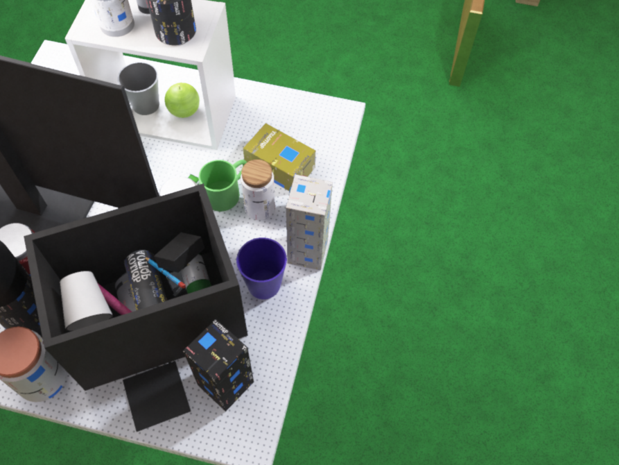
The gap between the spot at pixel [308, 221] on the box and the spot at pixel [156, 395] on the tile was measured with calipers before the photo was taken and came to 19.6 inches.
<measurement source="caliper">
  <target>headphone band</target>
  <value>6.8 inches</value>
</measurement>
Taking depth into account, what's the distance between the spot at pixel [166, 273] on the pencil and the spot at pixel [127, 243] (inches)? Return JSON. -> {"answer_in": 5.8}
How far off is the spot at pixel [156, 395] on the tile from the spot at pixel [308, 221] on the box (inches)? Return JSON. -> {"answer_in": 19.6}
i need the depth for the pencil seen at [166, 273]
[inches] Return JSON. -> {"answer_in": 54.5}
